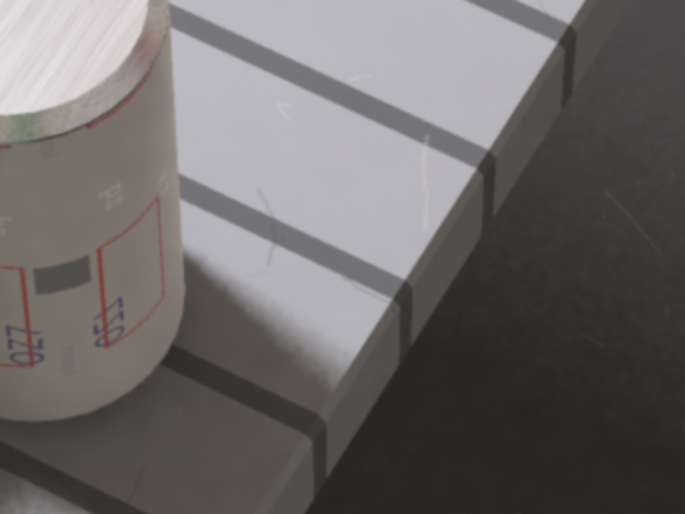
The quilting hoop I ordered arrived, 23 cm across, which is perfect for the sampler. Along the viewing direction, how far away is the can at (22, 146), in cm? approx. 97.9 cm
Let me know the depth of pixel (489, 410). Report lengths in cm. approx. 209.3 cm
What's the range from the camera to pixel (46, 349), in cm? approx. 104.8 cm
